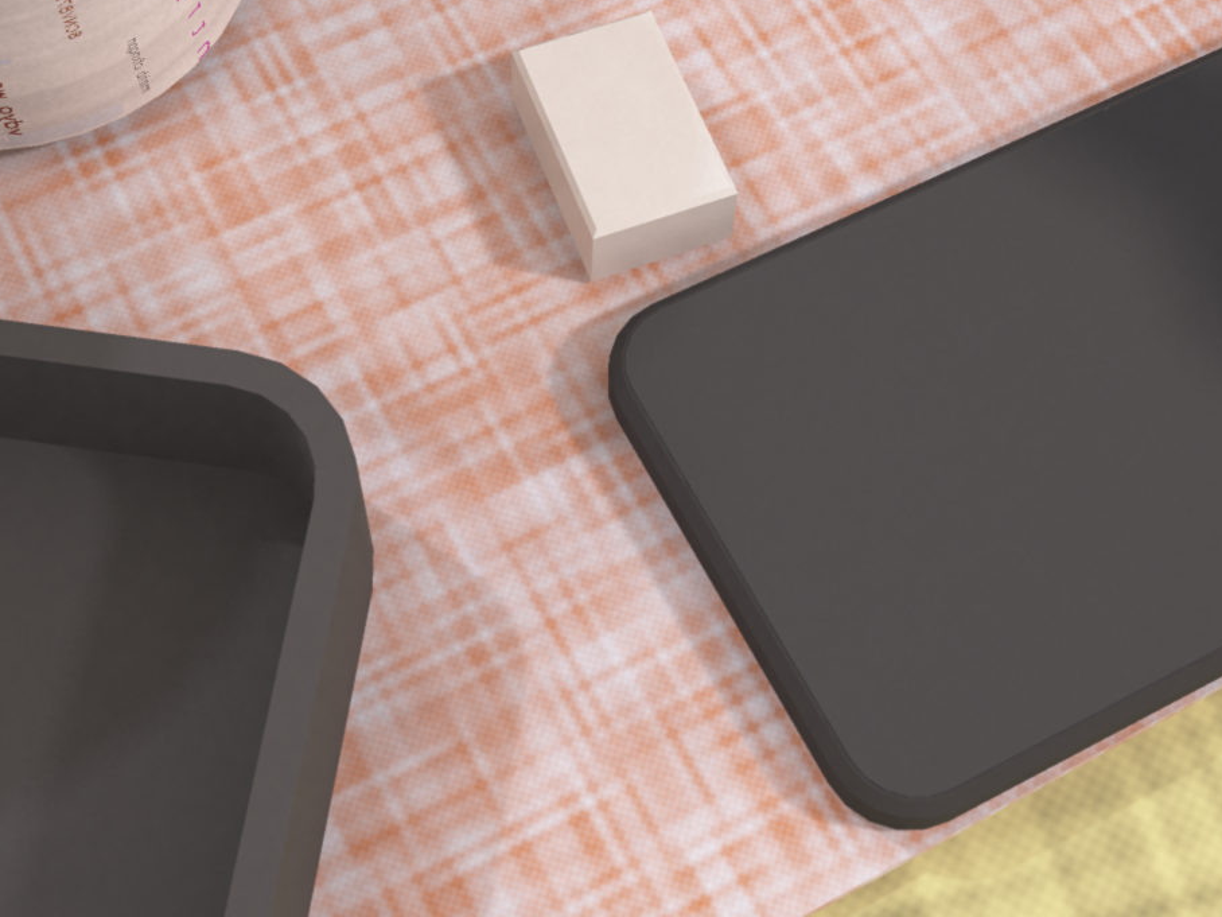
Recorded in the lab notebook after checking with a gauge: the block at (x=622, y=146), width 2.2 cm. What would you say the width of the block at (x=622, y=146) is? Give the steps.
Real size ≈ 2.2 cm (your figure)
Answer: 2.2 cm
